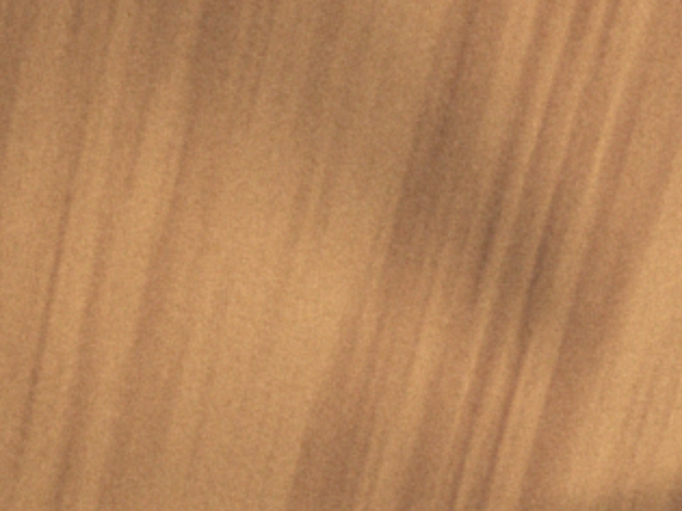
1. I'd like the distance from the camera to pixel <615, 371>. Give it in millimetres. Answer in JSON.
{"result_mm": 154}
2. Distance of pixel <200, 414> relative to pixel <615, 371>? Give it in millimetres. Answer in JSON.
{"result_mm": 58}
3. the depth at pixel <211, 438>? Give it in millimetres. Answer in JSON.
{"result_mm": 164}
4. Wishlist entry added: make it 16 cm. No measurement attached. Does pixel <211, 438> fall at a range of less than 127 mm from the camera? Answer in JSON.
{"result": false}
